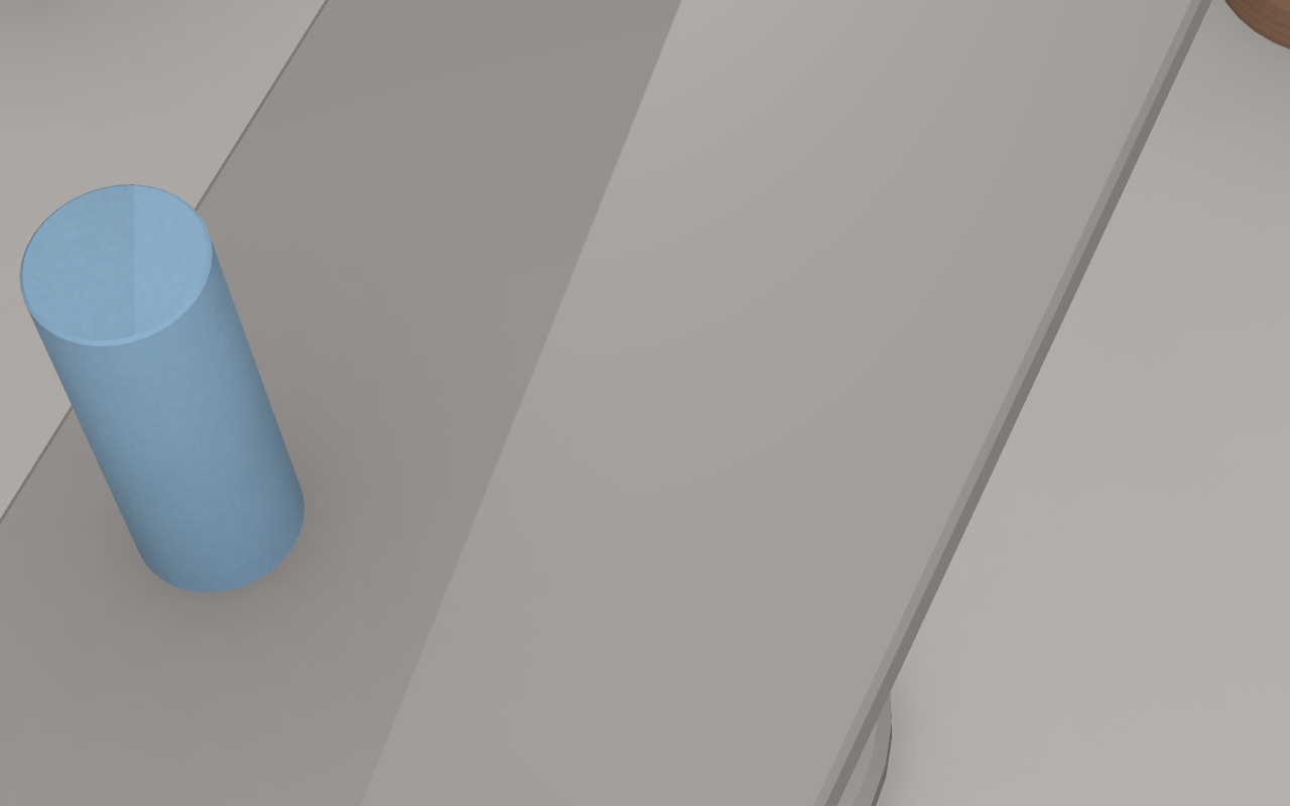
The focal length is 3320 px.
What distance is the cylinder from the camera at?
0.372 m
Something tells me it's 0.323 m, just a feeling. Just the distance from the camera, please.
0.372 m
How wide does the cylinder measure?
0.021 m
